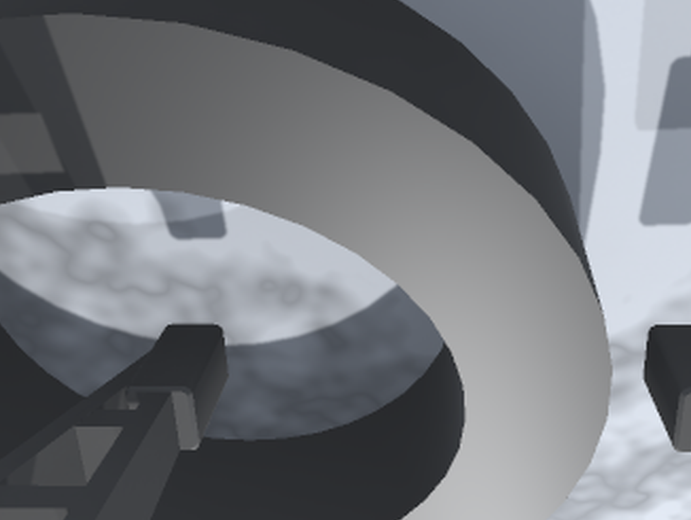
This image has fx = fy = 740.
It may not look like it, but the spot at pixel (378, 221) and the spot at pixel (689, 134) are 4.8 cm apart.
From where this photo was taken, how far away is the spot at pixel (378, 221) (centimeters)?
8 cm
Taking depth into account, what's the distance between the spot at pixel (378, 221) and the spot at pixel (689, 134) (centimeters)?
4.8 cm
